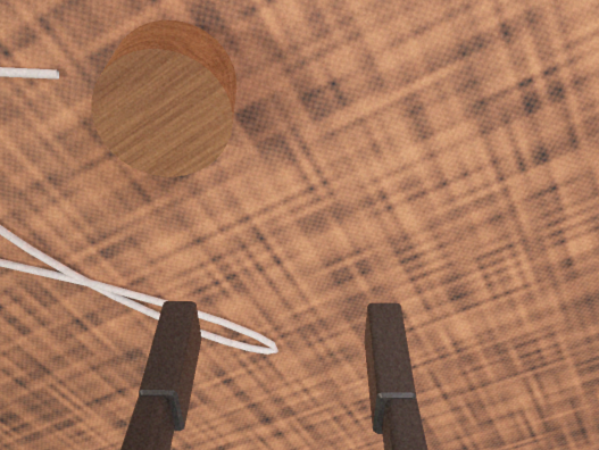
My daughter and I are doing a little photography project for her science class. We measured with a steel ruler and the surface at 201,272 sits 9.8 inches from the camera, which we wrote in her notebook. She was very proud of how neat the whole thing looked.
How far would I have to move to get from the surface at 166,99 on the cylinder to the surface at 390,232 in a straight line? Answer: 4.3 inches
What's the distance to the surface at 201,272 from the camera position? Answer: Using the given value, 9.8 inches.
